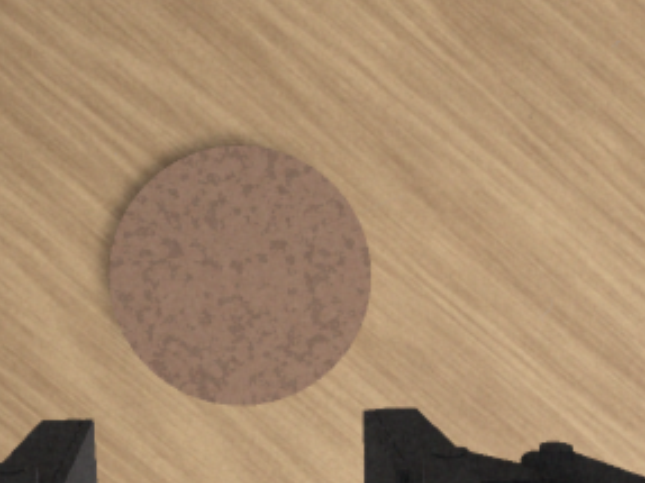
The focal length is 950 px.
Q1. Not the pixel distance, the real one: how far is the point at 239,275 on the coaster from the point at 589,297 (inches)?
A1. 5.5 inches

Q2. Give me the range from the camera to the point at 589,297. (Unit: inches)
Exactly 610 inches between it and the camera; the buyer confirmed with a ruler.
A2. I think there's been a mix-up: it looks like 15.4 inches, not 610 inches.

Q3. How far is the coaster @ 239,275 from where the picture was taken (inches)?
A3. 14.8 inches

